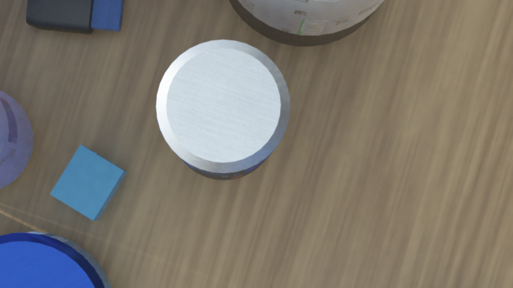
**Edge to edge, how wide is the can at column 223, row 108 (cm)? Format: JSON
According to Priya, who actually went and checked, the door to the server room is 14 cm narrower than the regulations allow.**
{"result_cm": 5.3}

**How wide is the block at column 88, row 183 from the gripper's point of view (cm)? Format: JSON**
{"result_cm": 2.6}

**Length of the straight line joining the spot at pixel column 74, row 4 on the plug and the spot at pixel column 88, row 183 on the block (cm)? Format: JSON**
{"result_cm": 8.9}

